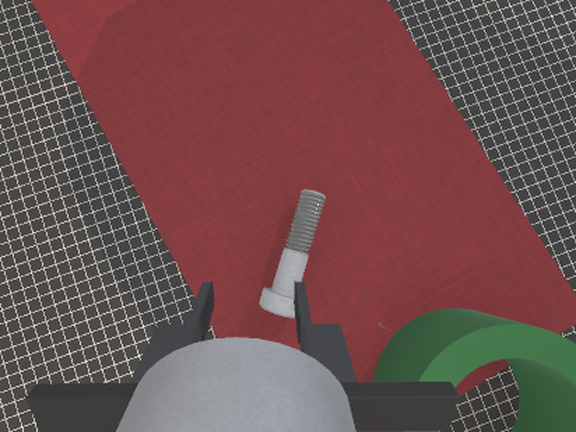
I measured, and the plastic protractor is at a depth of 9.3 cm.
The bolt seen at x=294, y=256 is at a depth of 18.3 cm.
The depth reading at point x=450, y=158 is 21.8 cm.
